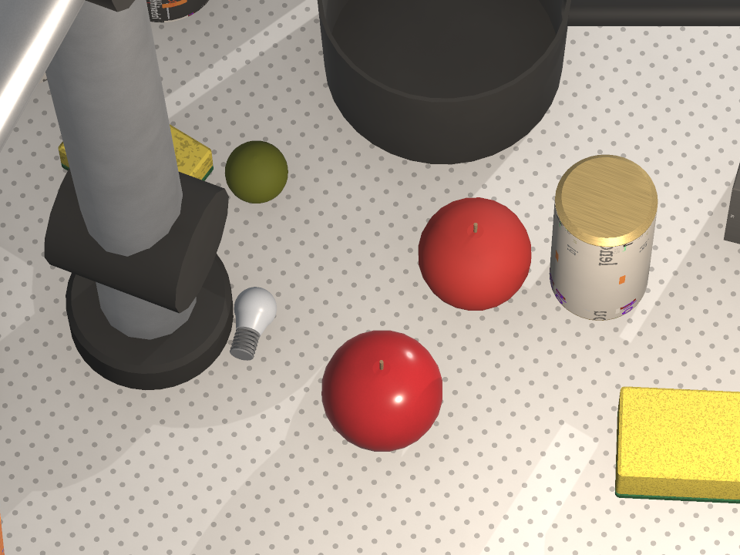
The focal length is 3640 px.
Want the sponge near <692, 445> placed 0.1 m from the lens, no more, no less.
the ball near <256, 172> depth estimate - 2.4 m
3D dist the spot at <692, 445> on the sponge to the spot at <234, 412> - 0.3 m
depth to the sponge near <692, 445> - 2.3 m
